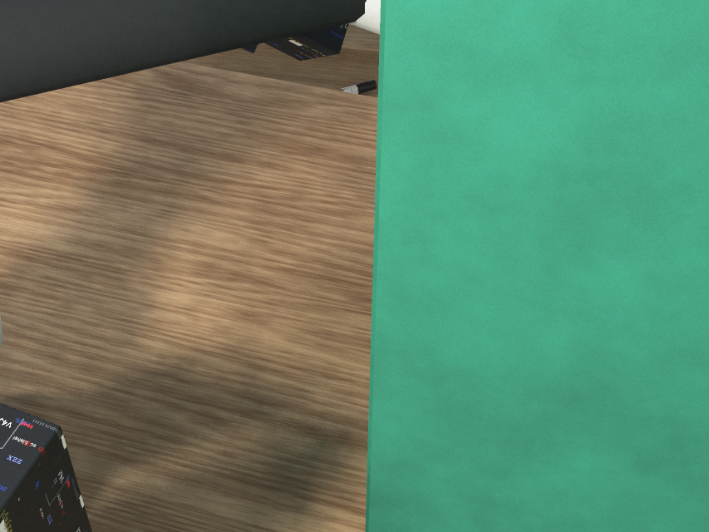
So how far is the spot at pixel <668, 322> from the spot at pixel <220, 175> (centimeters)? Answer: about 73.4 cm
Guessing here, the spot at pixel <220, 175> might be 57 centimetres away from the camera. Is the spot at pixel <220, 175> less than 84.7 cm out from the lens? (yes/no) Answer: no
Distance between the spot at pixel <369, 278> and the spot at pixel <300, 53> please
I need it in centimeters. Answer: about 20.6 cm
